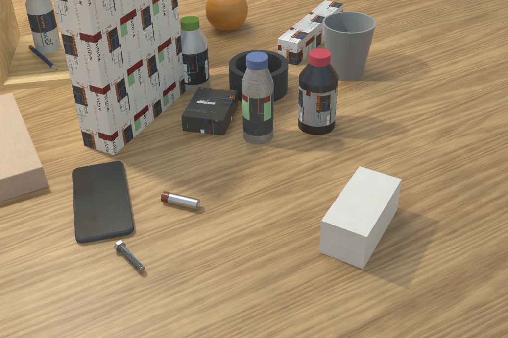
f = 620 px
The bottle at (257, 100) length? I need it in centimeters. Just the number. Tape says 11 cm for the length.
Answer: 11
